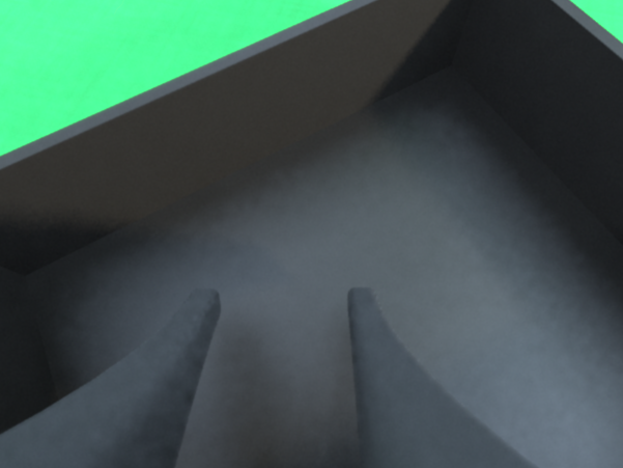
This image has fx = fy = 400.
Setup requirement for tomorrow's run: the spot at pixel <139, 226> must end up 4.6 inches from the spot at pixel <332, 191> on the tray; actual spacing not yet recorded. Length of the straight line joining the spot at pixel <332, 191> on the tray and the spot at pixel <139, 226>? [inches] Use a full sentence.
From the spot at pixel <332, 191> on the tray to the spot at pixel <139, 226> it is 2.4 inches.
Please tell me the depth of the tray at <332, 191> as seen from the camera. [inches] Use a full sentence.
The camera depth at the tray at <332, 191> is 5.1 inches.
